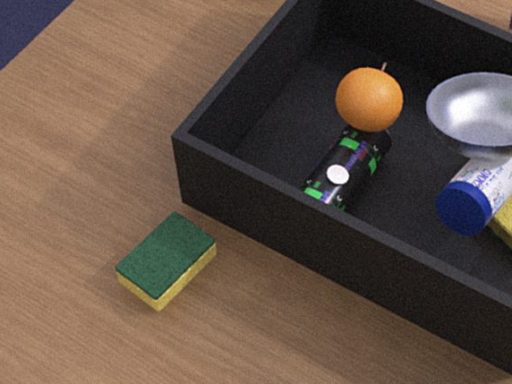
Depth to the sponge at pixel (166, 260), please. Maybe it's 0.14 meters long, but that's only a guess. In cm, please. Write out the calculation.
Real size: about 9.4 cm
Edge pixels: (133, 292), (198, 227)
Apparent size = sqrt((198 - 133)^2 + (292 - 227)^2) = 92 px
Focal length: about 1320 px
Distance from the camera = focal length * real size / apparent size = 1320 * 9.4 / 92 = 134.9 cm
